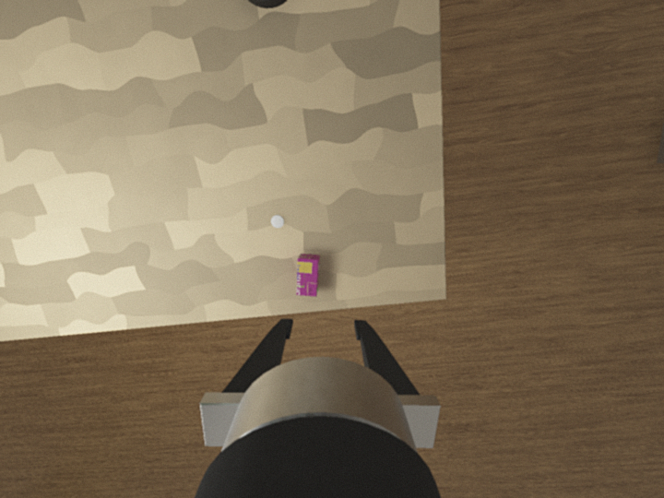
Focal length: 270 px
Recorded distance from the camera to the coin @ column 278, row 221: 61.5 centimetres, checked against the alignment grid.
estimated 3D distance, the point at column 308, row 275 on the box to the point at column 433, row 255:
28.7 centimetres.
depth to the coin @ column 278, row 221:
61.5 centimetres.
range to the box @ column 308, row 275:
60.9 centimetres.
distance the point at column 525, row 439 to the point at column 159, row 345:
258.8 centimetres.
